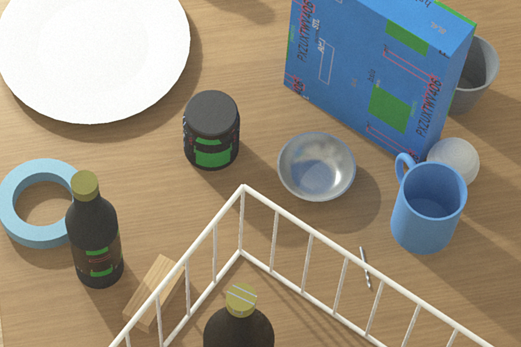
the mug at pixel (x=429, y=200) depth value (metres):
1.64
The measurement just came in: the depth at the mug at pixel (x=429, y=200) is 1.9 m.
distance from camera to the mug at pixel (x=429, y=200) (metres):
1.9
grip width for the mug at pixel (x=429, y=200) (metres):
0.09
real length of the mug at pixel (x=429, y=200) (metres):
0.14
